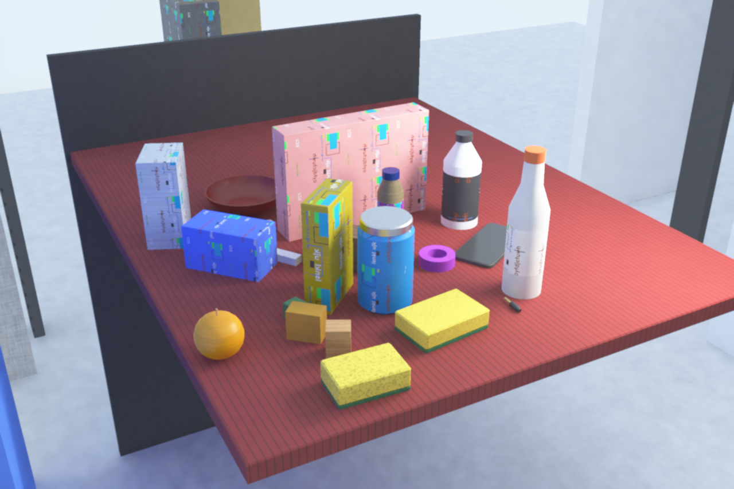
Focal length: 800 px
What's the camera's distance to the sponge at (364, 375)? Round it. 39 in
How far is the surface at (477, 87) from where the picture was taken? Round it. 208 in
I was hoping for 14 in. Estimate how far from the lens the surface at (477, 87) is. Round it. 208 in
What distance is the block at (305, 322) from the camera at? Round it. 43 in
